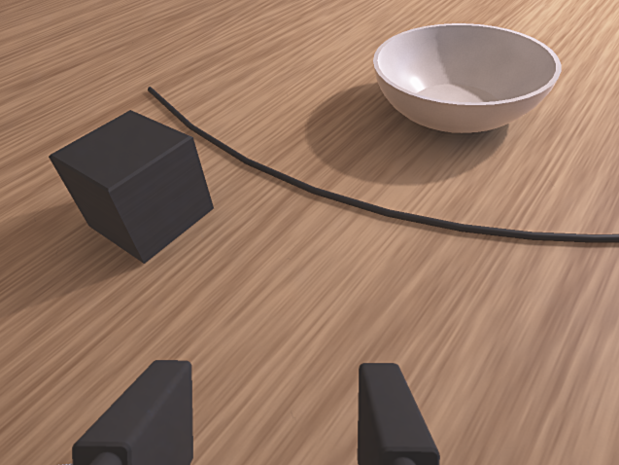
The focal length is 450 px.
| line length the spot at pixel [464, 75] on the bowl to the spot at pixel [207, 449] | 31 cm |
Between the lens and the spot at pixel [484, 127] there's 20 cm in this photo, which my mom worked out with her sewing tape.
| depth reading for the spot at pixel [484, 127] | 20 cm |
